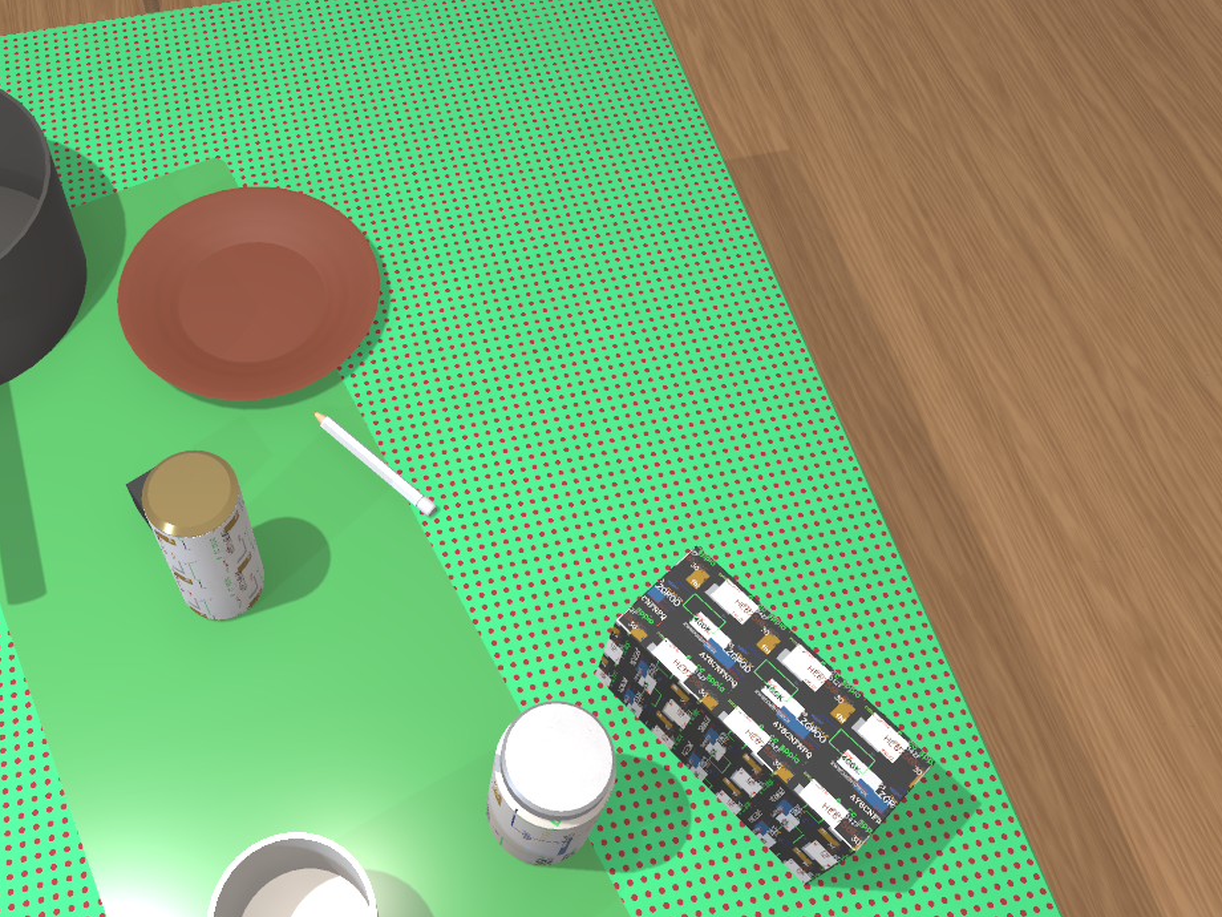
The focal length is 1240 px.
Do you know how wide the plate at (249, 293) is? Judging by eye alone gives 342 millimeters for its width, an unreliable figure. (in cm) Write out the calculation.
Distance from the camera ~ 88.6 cm
Edges: (117, 300), (378, 287)
Apparent size = sqrt((378 - 117)**2 + (300 - 287)**2) = 261 px
Physical size = distance from the camera * apparent size / focal length = 88.6 * 261 / 1240 = 18.6 cm
